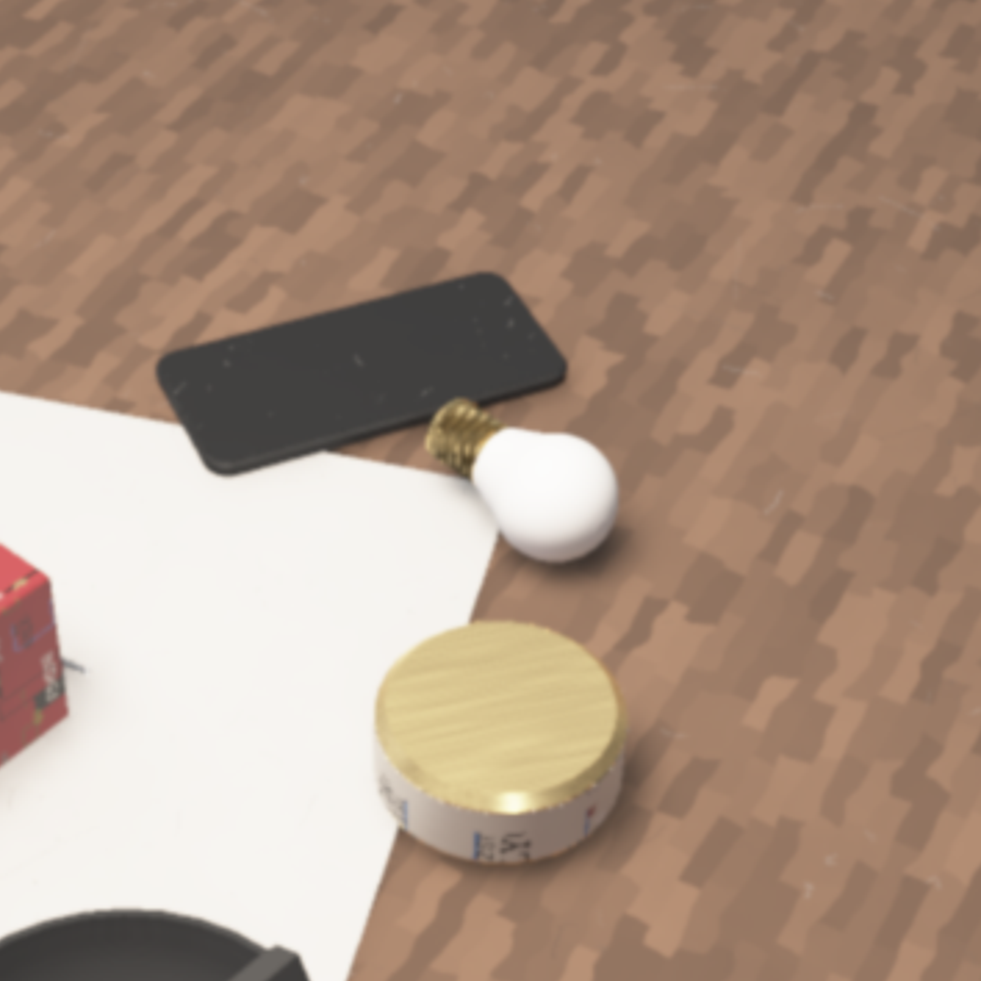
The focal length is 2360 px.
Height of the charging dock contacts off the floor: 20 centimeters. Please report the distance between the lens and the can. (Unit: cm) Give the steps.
Actual span ≈ 8.2 cm
Edge pixels: (375, 742), (624, 742)
Span in pixels = 624 - 375 = 249 px
Distance from the camera = focal length × actual span / span in pixels = 2360 × 8.2 / 249 = 77.7 cm
